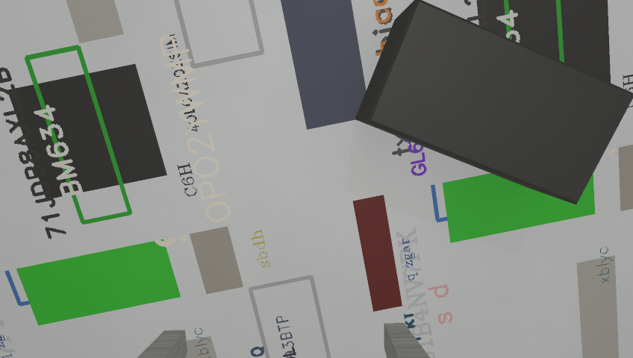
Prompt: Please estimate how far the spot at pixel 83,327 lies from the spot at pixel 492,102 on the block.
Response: 17.4 centimeters

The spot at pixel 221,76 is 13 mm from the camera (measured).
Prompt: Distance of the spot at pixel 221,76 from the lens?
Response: It looks closer to 13 centimeters, so I'd double-check that 13 mm.

